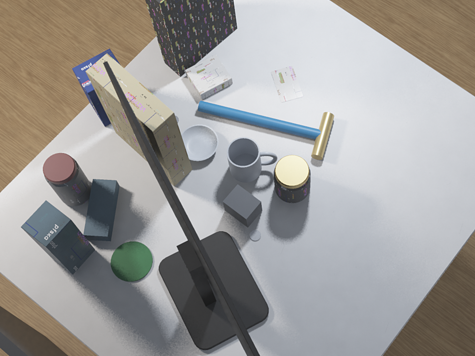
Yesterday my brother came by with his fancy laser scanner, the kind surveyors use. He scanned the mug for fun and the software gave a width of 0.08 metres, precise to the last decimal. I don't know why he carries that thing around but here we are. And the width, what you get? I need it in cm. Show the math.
Real size = 8.0 cm, as given
There's nothing to calculate: the width is 8.0 cm.
